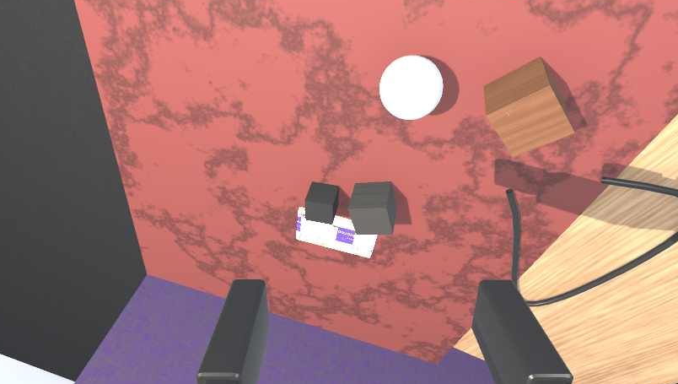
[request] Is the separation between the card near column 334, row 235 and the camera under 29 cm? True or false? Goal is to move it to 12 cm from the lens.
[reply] false
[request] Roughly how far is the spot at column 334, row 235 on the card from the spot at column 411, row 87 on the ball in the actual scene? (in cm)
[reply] 22 cm
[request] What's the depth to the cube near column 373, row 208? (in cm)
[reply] 35 cm
